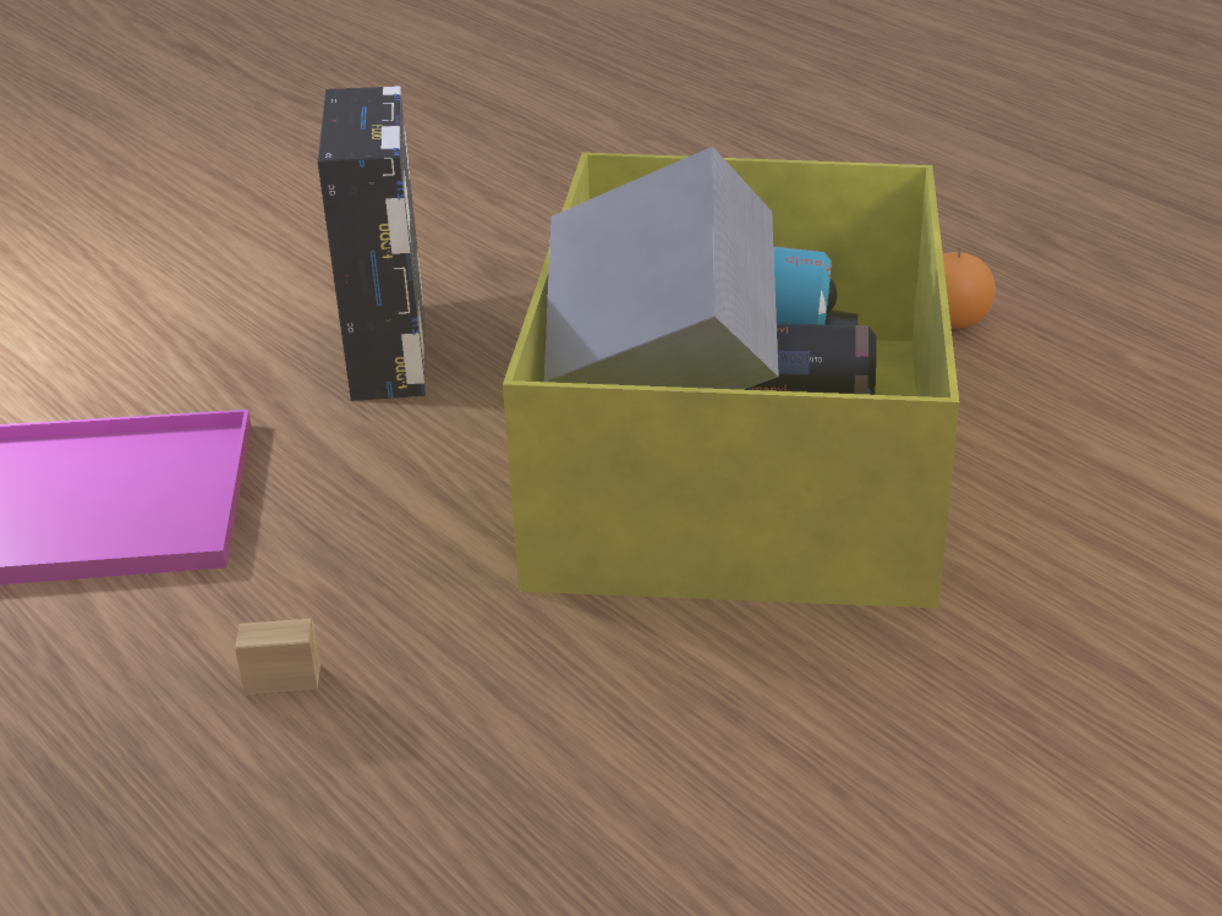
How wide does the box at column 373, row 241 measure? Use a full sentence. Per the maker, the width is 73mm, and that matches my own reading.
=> In reality, the box at column 373, row 241 is 73mm wide.
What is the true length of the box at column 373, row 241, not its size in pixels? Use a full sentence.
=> The true length of the box at column 373, row 241, not its pixel size, is 278mm.
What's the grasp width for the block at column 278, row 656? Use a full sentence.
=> Edge to edge, the block at column 278, row 656 spans 54mm.
